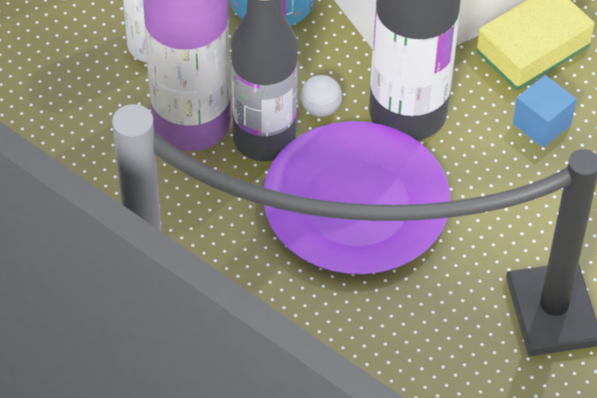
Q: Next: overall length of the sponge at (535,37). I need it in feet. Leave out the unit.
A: 0.3
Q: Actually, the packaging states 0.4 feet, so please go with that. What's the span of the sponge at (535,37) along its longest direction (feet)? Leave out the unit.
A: 0.4
